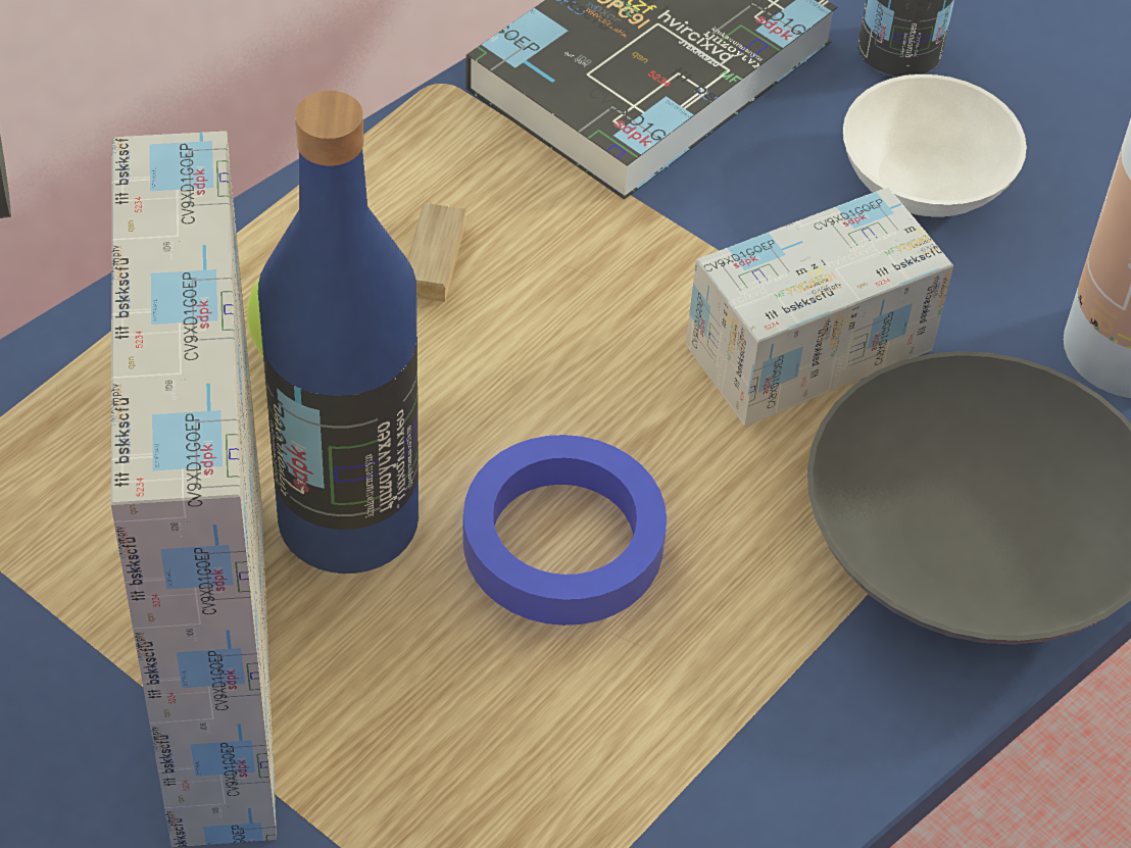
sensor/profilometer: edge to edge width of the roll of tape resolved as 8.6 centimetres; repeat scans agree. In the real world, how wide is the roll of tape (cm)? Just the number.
8.6

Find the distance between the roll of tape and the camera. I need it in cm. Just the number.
102.7

